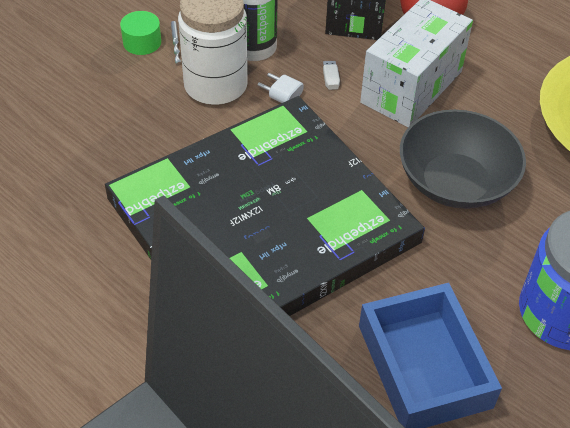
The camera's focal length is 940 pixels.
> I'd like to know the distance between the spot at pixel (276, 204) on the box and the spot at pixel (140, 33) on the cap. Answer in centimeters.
Around 29 cm, point to point.
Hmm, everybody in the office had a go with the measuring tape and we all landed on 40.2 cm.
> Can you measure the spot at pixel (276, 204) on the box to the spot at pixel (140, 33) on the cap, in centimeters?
Straight line: 40.2 cm.
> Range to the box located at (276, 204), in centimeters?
Depth: 126.9 cm.
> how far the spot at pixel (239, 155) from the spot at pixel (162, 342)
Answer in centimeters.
Straight line: 37.4 cm.
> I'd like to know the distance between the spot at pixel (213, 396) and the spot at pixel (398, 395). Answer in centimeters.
It comes to 22.8 cm.
